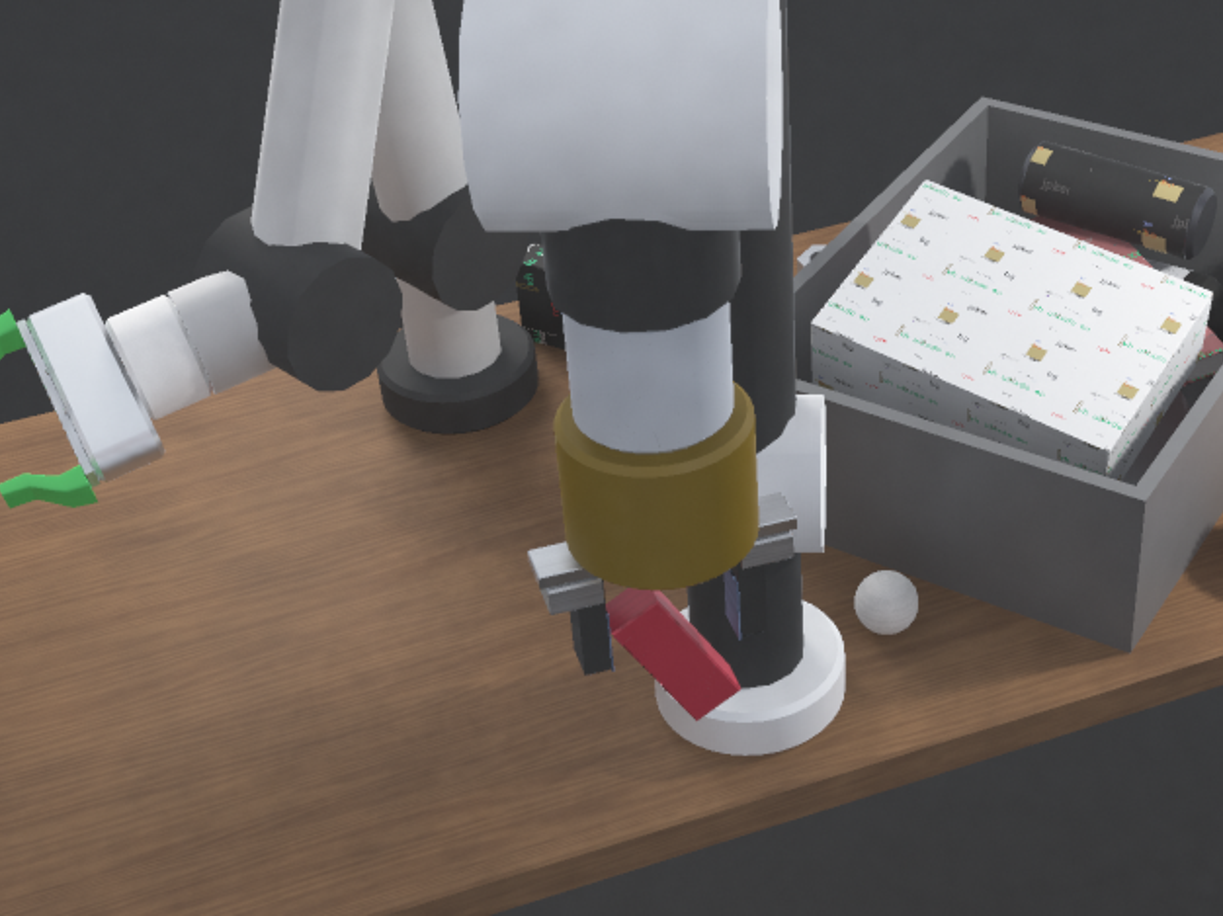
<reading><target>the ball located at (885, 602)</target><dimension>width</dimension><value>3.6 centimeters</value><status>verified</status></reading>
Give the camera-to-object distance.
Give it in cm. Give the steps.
True size ≈ 3.6 cm, as given
Opposite edges: (854, 602), (917, 602)
Size in pixels = 917 − 854 = 63 px
Focal length ≈ 2050 px
Distance from the camera = focal length × true size / size in pixels = 2050 × 3.6 / 63 = 117.1 cm
